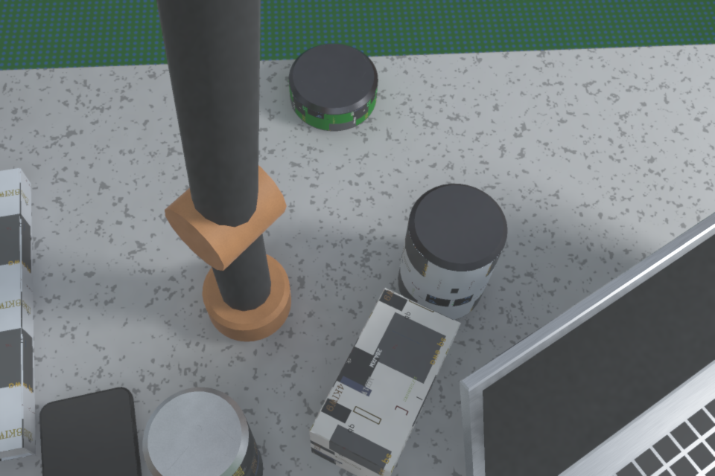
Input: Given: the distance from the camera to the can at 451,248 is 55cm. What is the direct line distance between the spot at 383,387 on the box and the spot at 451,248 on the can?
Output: approximately 11.1cm
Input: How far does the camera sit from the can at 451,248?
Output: 55cm
